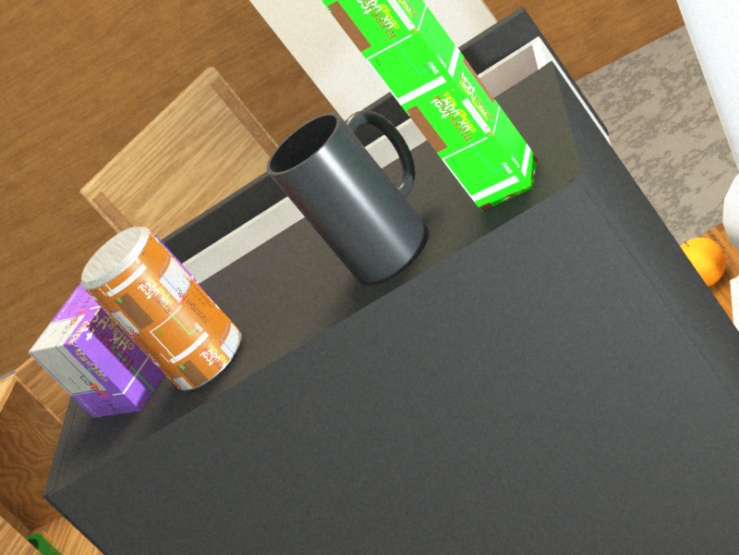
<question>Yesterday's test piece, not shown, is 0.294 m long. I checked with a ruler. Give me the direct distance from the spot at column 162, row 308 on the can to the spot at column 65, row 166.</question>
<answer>3.709 m.</answer>
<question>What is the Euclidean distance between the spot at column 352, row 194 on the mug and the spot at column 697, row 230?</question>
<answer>2.385 m.</answer>
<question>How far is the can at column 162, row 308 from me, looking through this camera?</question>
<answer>1.121 m.</answer>
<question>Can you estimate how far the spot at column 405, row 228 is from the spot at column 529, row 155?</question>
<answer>0.104 m.</answer>
